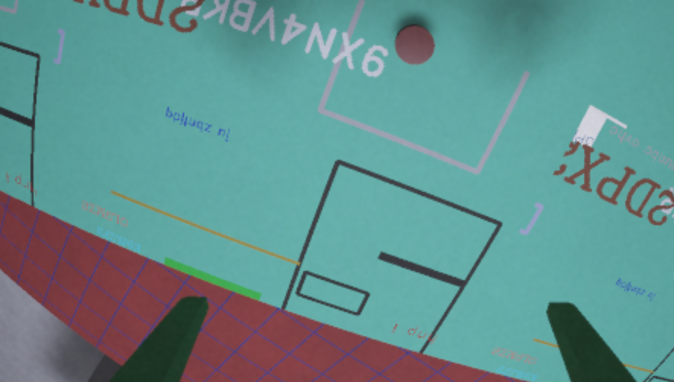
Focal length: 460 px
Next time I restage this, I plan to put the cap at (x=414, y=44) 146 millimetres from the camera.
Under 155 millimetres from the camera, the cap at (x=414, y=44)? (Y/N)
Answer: N.
